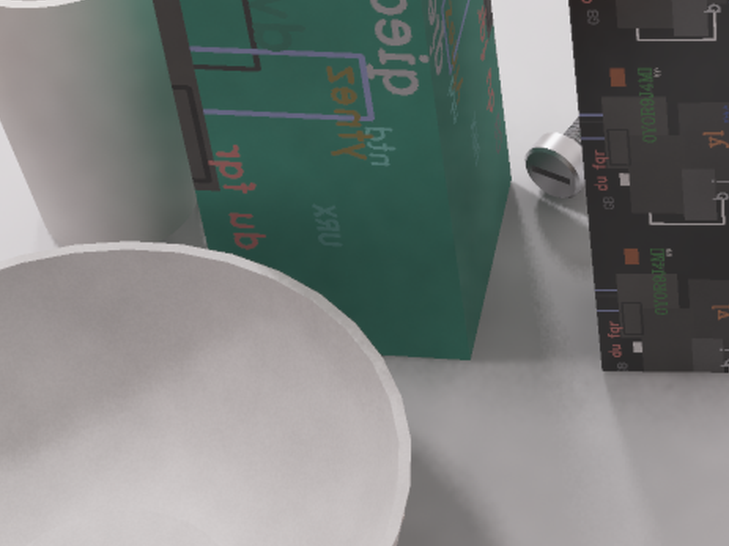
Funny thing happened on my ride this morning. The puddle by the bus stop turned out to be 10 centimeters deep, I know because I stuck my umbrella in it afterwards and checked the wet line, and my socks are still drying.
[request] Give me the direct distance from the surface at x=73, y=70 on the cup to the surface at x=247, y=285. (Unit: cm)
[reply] 8 centimeters
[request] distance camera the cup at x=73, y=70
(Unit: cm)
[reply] 80.3 centimeters
